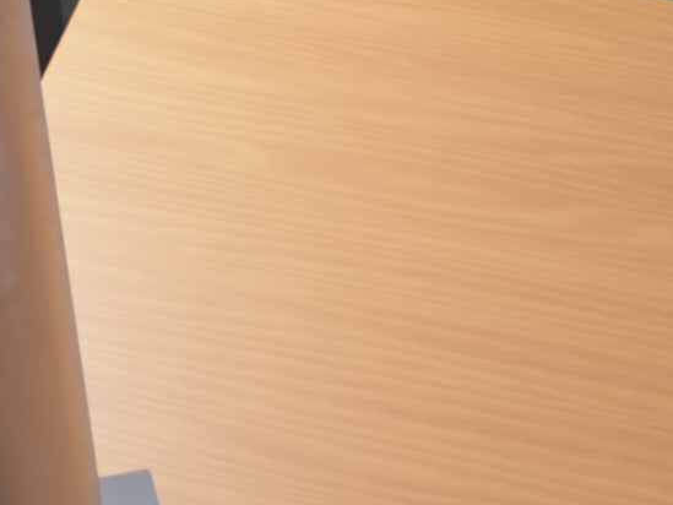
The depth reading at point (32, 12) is 182 cm.
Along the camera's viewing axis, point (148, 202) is 80 cm out.
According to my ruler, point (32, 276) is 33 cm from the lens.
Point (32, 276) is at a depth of 33 cm.
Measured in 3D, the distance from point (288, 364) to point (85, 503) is 32 cm.
